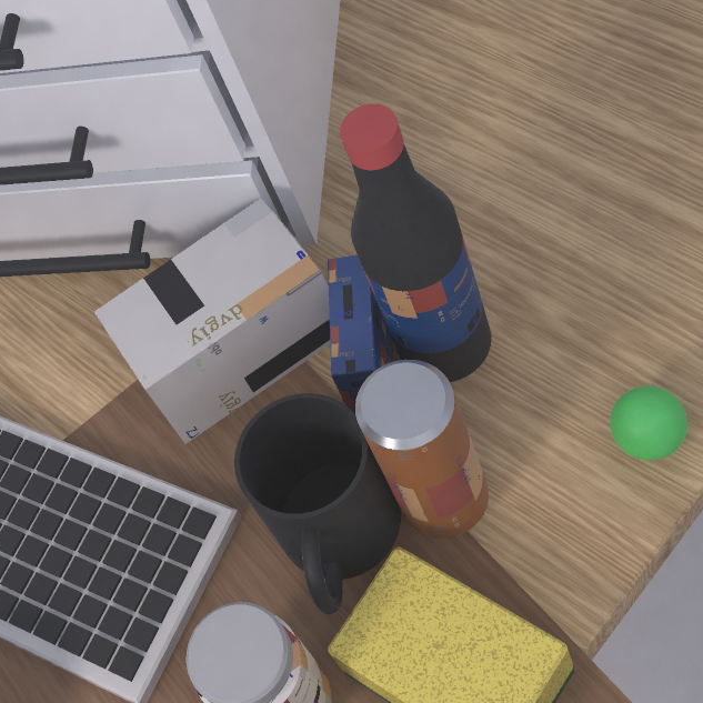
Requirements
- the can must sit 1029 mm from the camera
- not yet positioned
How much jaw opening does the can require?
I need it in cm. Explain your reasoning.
Distance from the camera ≈ 79.9 cm
Edge pixels: (381, 470), (467, 428)
Size in the image = √((467 − 381)² + (470 − 428)²) = 96 px
Focal length ≈ 1490 px
Physical size = distance from the camera × size in the image ÷ focal length = 79.9 × 96 ÷ 1490 = 5.1 cm
